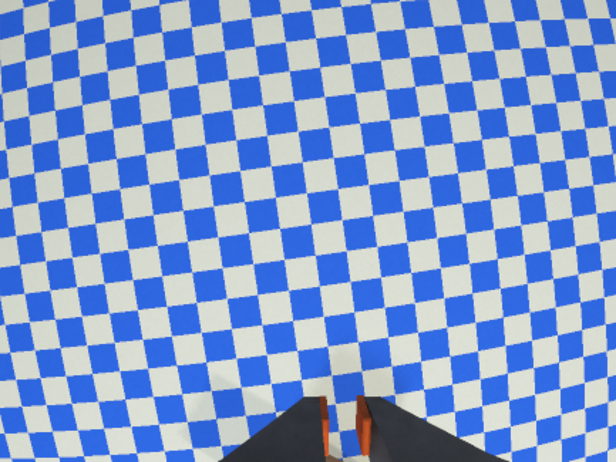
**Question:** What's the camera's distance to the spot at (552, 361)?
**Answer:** Estimated at 32.1 cm.

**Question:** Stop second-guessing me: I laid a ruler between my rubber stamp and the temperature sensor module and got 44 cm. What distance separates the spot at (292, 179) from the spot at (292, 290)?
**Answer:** Approximately 5.9 cm.

